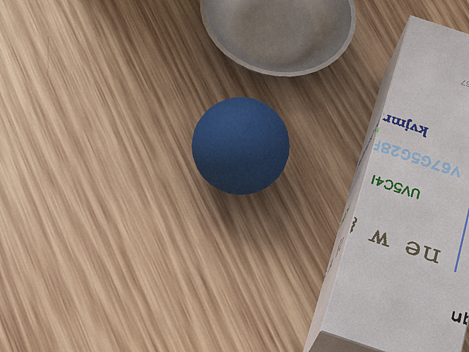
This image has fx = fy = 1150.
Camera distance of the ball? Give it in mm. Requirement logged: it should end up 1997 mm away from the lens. ~640 mm
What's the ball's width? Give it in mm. ~55 mm
